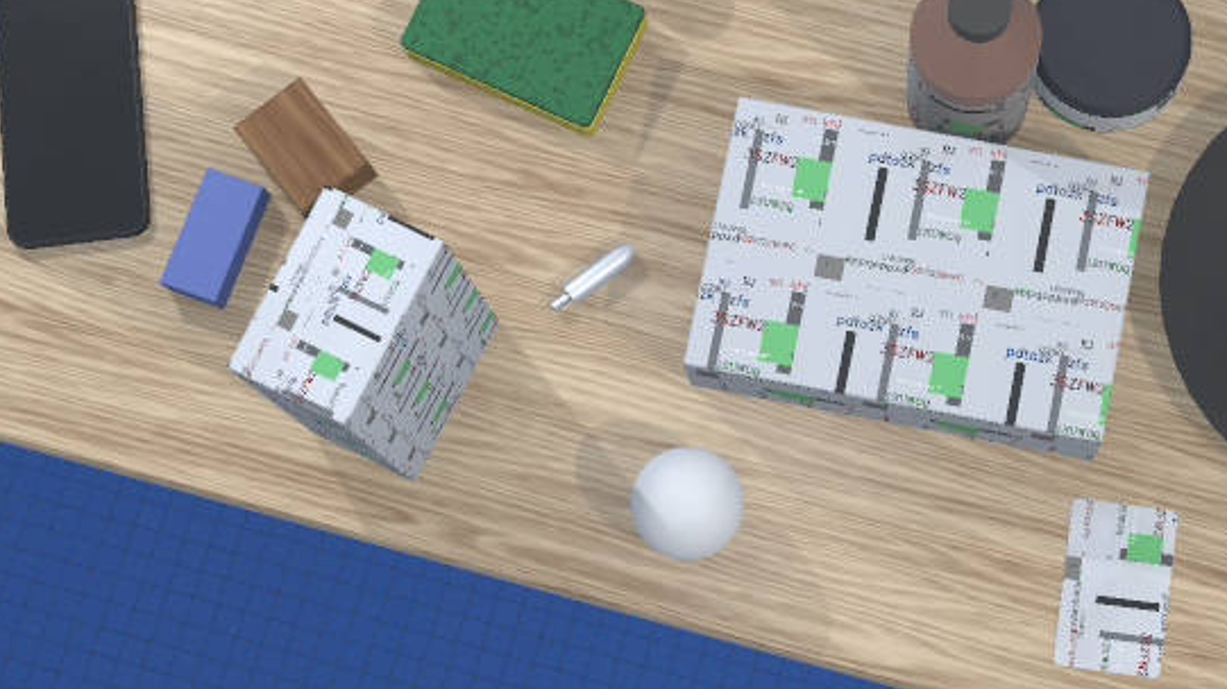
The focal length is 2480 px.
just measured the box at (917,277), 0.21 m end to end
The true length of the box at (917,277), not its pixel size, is 0.21 m.
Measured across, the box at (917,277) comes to 0.15 m.
